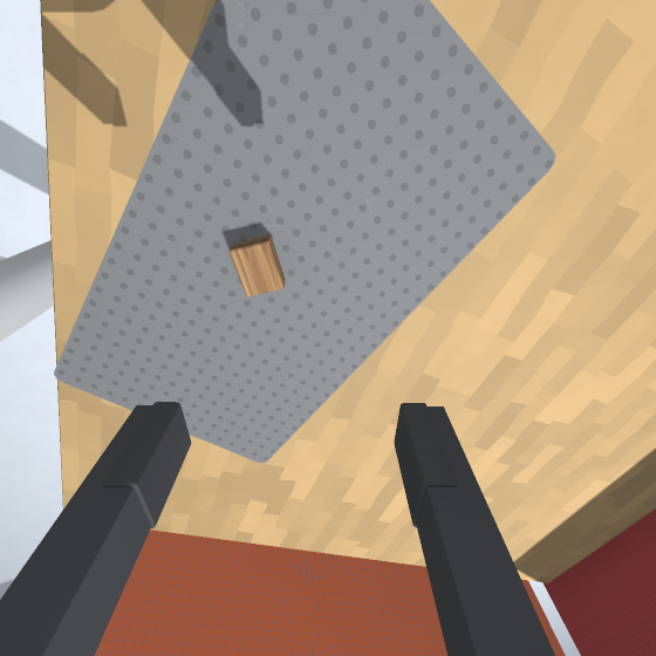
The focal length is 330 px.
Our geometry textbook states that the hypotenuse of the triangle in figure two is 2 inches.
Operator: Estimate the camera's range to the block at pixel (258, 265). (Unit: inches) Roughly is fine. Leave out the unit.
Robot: 10
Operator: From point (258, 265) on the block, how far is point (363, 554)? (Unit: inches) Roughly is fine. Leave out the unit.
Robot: 21
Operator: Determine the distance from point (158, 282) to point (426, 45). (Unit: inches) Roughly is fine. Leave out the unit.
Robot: 11
